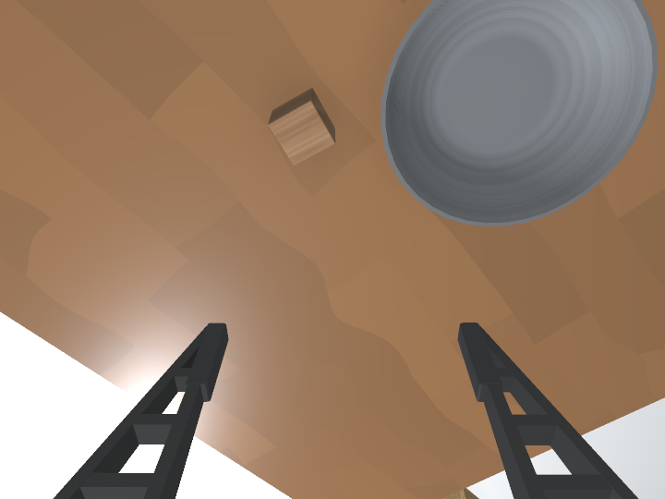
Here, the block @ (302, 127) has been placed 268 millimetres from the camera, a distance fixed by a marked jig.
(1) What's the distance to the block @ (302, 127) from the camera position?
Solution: I'll go with the given 268 millimetres.
